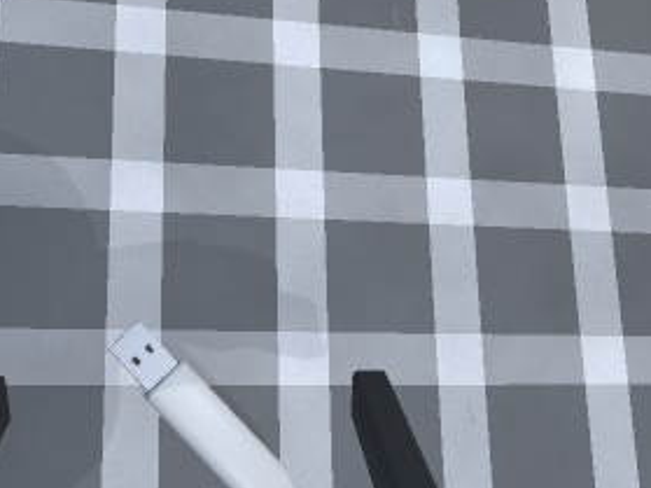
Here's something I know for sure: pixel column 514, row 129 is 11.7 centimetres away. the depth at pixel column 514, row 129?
11.7 centimetres.
